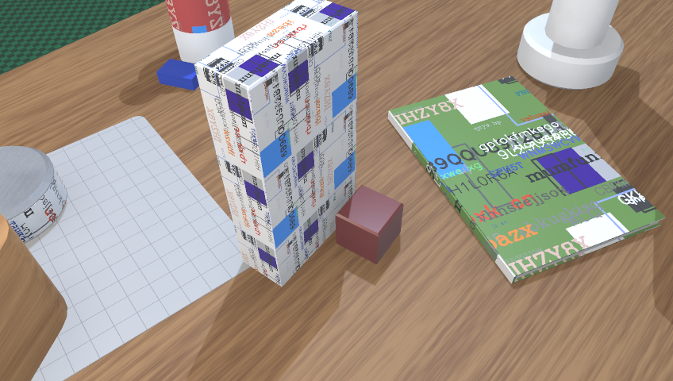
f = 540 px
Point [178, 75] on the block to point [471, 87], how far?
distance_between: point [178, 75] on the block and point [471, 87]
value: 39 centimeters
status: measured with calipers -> 39 centimeters
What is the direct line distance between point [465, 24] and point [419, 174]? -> 34.2 centimeters
